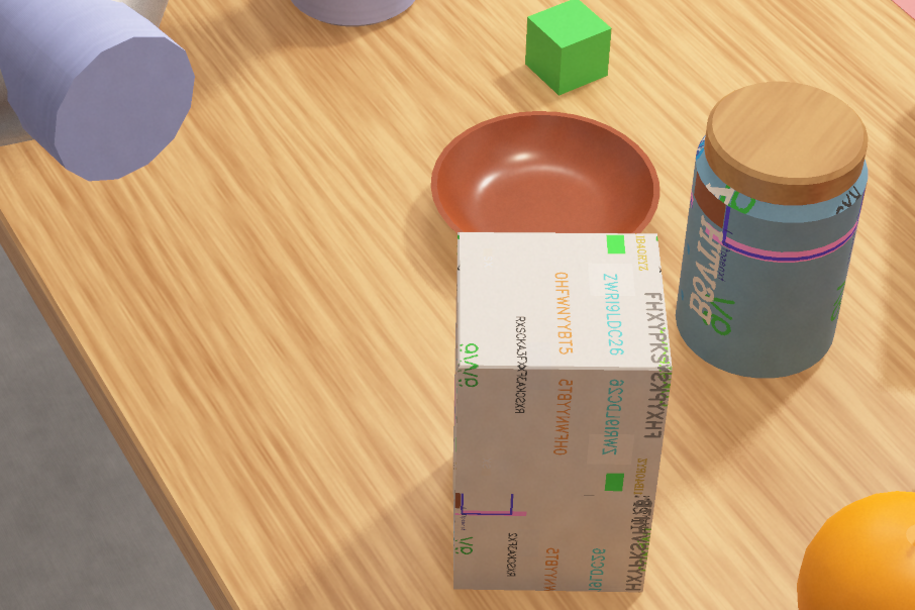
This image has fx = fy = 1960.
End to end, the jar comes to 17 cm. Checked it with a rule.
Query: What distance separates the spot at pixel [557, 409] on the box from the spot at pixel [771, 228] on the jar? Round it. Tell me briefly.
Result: 19 cm
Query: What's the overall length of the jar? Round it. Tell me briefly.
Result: 17 cm.
